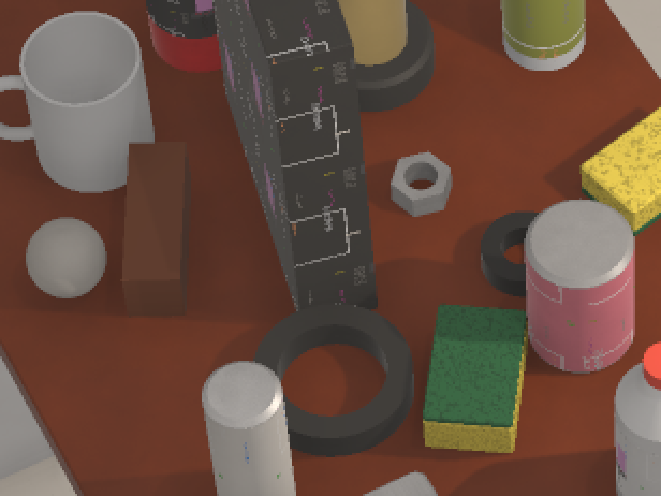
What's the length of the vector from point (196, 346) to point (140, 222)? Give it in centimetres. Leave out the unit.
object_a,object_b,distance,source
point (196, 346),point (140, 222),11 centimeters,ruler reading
11
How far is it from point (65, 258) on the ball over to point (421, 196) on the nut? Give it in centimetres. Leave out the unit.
29
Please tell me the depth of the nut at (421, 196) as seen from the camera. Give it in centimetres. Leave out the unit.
320
